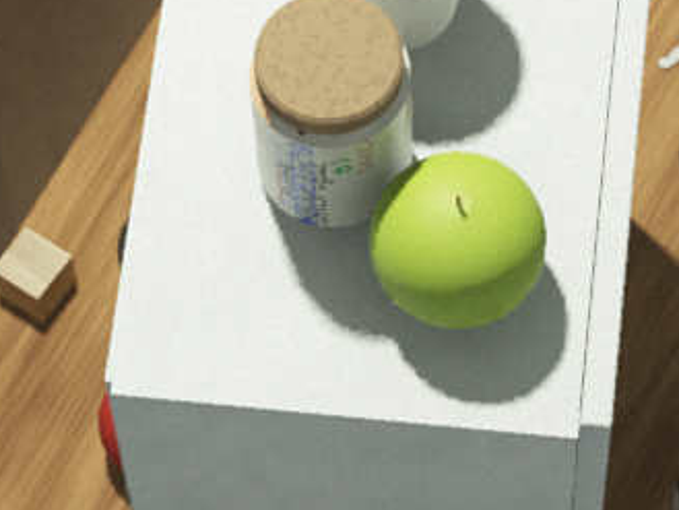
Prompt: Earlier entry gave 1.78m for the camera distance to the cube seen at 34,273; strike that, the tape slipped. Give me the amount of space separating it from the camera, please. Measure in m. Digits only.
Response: 2.35

